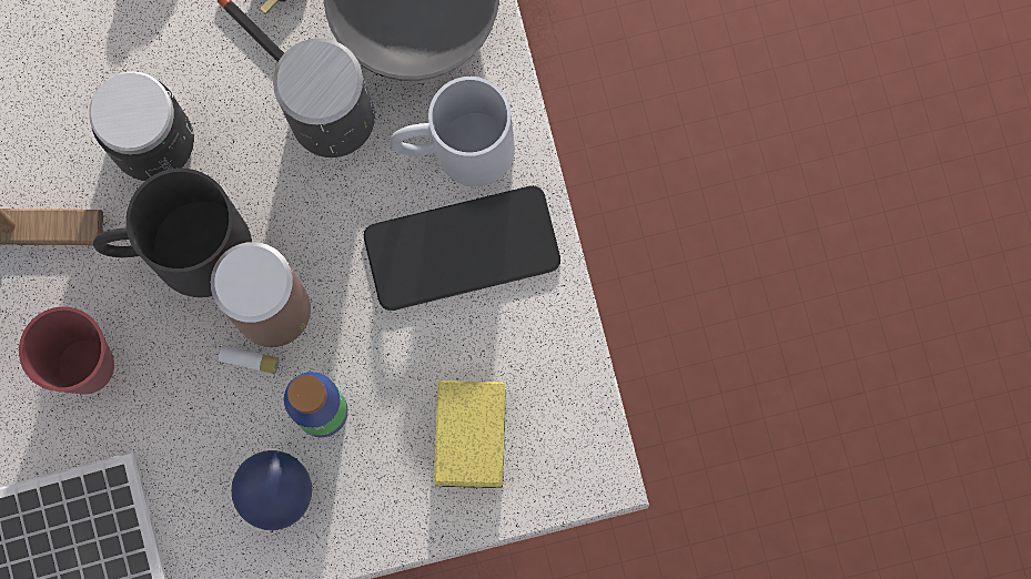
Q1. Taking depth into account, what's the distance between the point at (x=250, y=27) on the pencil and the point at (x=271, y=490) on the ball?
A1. 0.42 metres

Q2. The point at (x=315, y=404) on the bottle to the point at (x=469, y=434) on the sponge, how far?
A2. 0.14 metres

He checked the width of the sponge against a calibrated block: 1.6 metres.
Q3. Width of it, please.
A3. Roughly 0.06 metres. The 1.6 metres figure must have the wrong number or unit.

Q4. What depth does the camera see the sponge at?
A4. 1.72 metres

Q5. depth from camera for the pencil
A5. 1.8 metres

